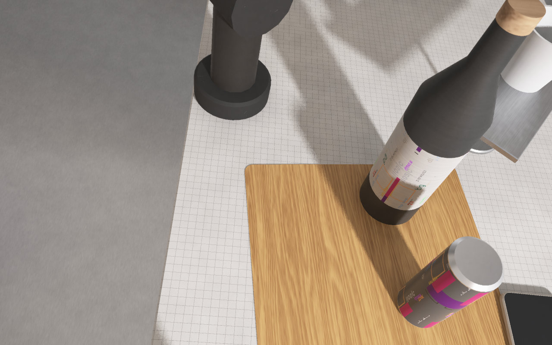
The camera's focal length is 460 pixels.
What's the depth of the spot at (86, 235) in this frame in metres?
1.477
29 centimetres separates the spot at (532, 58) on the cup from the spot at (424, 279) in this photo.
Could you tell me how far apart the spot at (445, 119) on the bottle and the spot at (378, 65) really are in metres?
0.339
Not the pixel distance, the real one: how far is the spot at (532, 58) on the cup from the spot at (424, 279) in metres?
0.29
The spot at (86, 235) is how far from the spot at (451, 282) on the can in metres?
1.312
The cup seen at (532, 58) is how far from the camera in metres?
0.533
